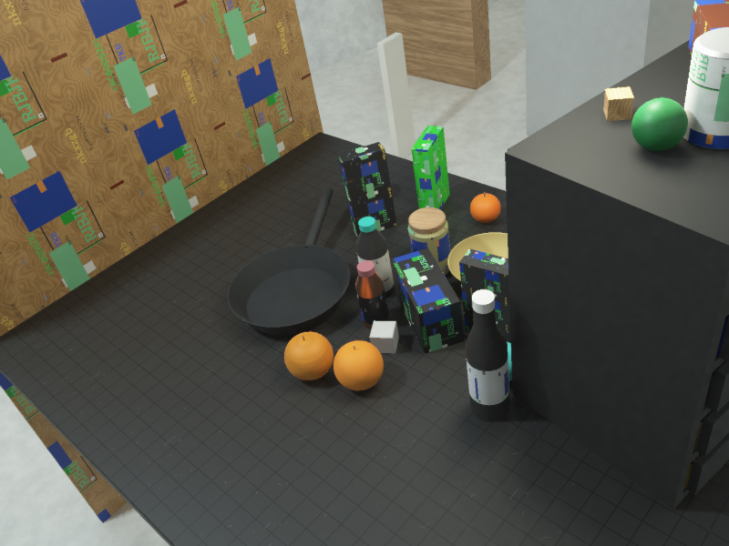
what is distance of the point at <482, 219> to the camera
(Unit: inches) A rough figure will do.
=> 56 in
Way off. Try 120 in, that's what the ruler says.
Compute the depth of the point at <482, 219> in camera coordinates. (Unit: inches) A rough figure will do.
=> 120 in
